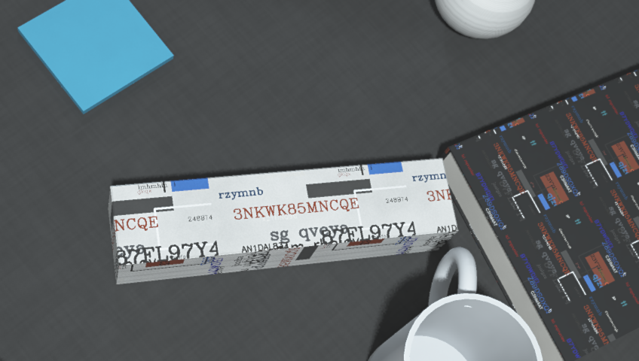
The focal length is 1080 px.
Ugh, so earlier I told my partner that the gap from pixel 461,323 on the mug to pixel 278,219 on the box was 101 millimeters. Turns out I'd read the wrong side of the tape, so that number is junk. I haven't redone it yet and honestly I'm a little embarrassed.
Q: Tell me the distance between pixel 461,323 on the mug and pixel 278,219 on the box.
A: 118 millimeters.
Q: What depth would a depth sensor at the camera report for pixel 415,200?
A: 628 millimeters.
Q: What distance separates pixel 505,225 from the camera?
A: 646 millimeters.
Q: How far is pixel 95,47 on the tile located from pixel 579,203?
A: 311 millimeters.
